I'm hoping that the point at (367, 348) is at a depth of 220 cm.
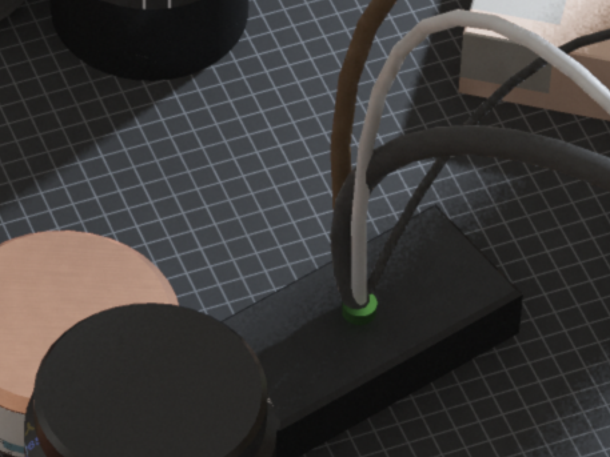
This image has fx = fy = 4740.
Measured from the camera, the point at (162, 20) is 176 cm away.
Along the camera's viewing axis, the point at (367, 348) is 167 cm out.
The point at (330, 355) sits 167 cm from the camera.
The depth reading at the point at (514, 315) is 170 cm.
